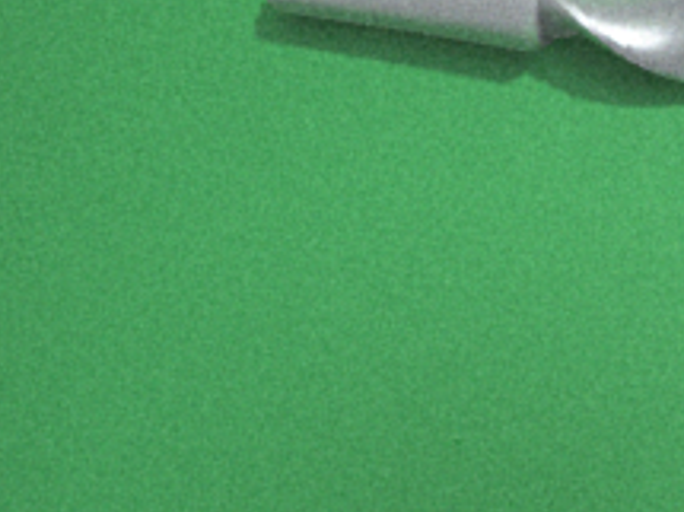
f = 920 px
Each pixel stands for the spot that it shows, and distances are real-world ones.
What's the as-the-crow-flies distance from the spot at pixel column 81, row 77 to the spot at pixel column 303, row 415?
~7.7 centimeters.
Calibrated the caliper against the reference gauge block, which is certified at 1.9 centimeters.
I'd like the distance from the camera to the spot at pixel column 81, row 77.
~16.4 centimeters.
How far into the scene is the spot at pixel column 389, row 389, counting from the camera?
~12.4 centimeters.
